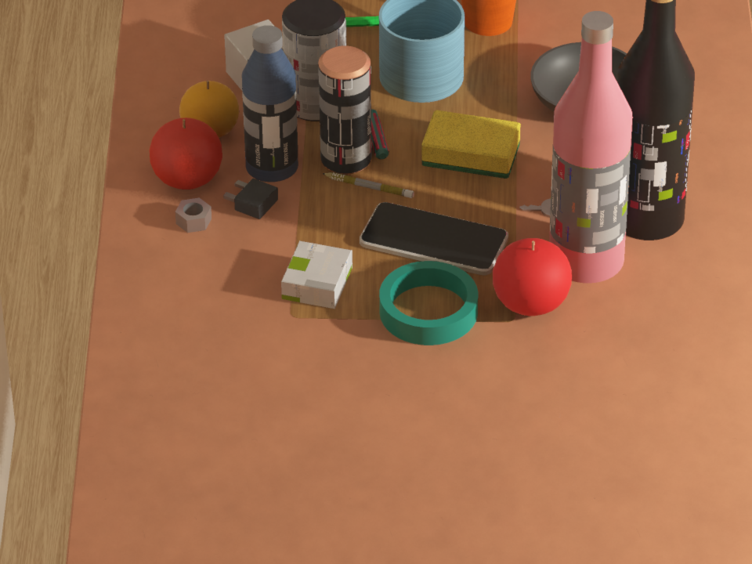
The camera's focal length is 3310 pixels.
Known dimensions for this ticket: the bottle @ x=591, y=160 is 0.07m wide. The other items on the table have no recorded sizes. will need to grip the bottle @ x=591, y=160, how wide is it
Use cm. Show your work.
Real size ≈ 7.0 cm, as given
Answer: 7.0 cm
